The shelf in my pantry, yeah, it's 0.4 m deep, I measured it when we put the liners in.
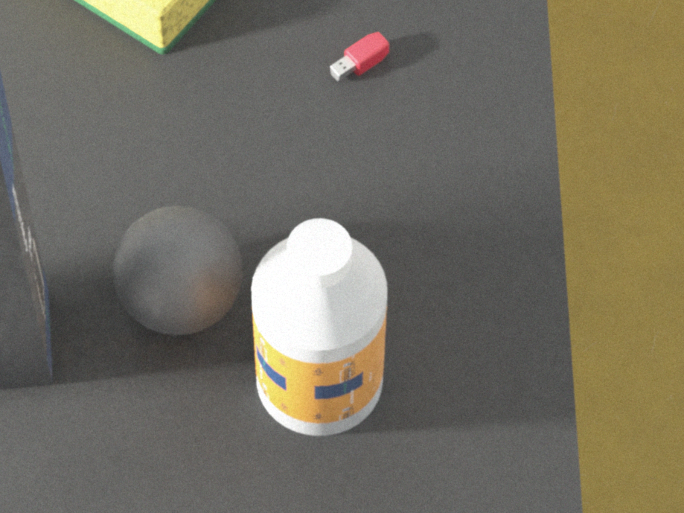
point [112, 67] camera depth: 1.31 m.
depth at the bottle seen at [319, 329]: 1.11 m.
